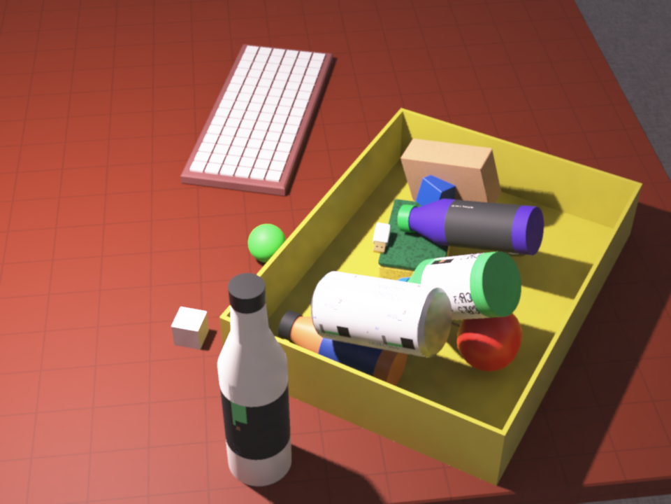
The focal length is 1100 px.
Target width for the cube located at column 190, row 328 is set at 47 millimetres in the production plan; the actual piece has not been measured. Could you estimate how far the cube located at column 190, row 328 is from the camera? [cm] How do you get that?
True size ≈ 3.9 cm
Edges: (172, 325), (207, 331)
Size in the image = √((207 − 172)² + (331 − 325)²) = 36 px
Distance from the camera = focal length × true size ÷ size in the image = 1100 × 3.9 ÷ 36 = 119.2 cm
